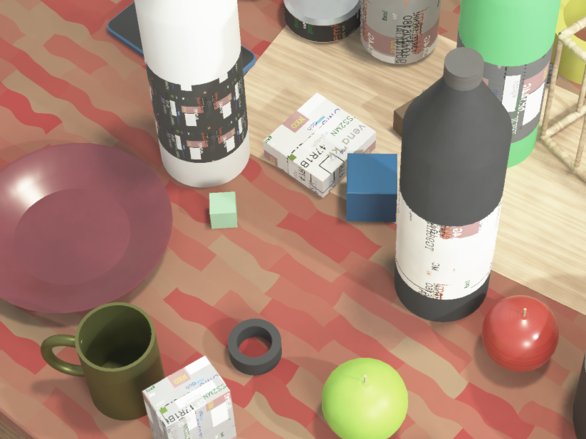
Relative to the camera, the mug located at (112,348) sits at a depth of 1.28 m.
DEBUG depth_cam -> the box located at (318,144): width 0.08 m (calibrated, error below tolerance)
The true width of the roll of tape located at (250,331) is 0.04 m.
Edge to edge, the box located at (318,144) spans 0.08 m.
